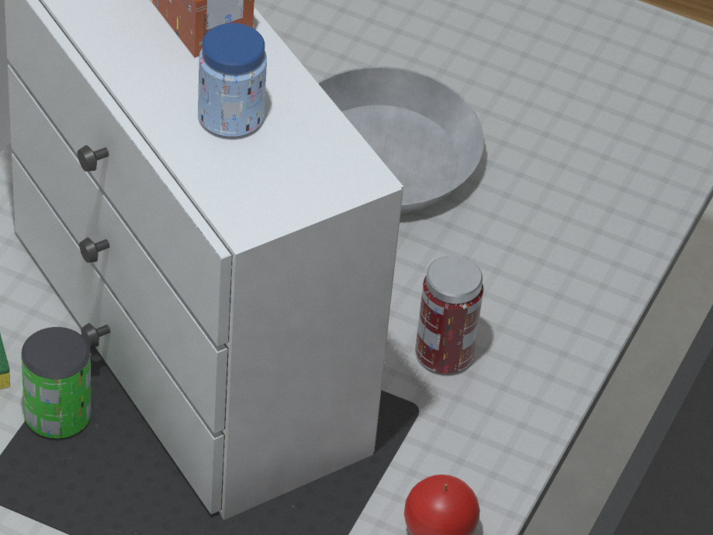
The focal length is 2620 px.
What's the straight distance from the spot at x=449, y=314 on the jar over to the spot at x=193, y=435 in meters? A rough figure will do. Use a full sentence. As the crow flies, the spot at x=449, y=314 on the jar to the spot at x=193, y=435 is 0.3 m.
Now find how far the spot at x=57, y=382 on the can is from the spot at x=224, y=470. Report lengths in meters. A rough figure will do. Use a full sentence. A string stretched from the spot at x=57, y=382 on the can to the spot at x=224, y=470 would measure 0.2 m.
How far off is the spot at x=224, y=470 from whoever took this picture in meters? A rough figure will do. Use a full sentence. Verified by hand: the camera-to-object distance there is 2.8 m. The range from the camera to the spot at x=224, y=470 is 2.8 m.
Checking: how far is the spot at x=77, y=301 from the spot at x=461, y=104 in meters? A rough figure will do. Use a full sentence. The direct distance between the spot at x=77, y=301 and the spot at x=461, y=104 works out to 0.6 m.
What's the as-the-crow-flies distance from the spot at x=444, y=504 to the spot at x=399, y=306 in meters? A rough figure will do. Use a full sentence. The vector from the spot at x=444, y=504 to the spot at x=399, y=306 has a length of 0.4 m.
